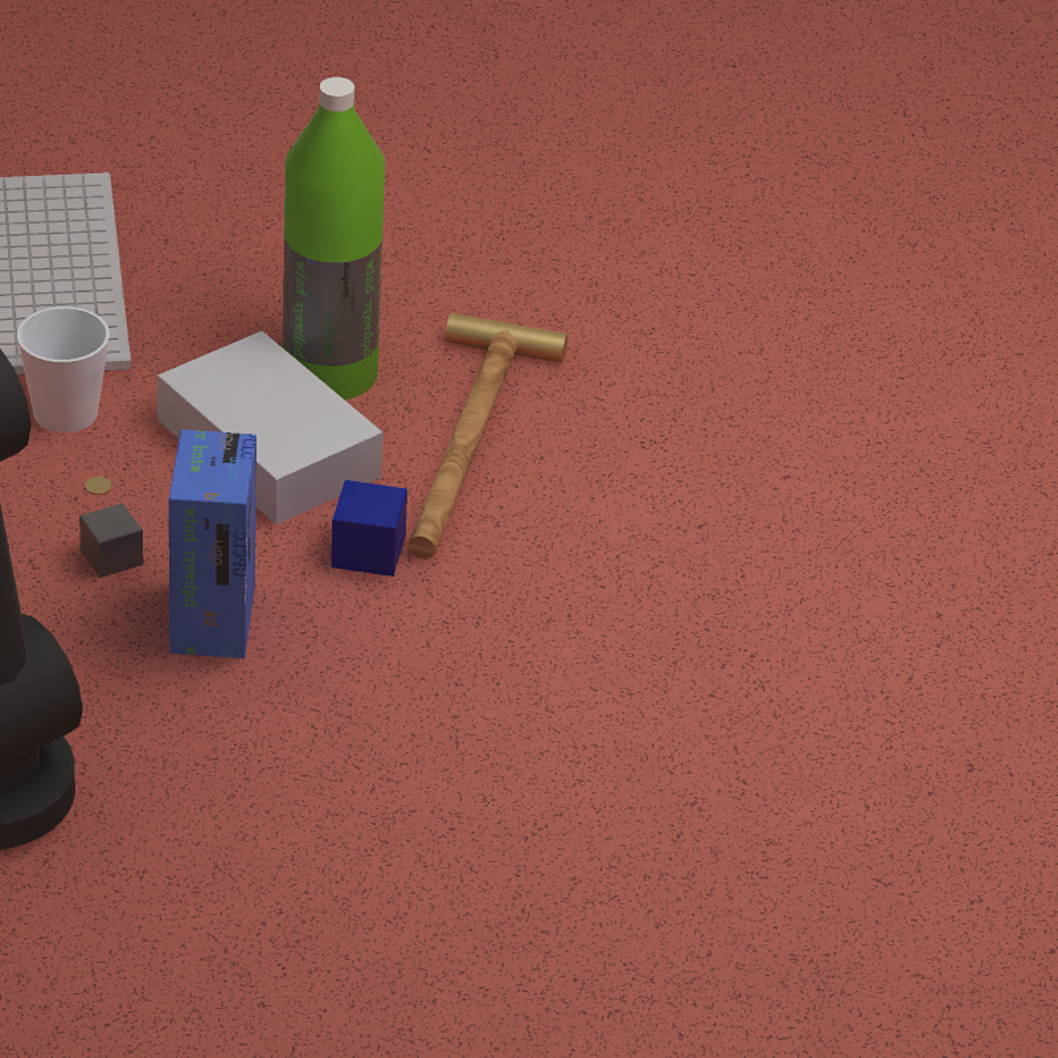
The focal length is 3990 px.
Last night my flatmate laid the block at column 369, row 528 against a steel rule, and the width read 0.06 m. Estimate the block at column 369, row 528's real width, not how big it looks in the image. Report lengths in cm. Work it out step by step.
True span = 6.0 cm (from the question)
Answer: 6.0 cm
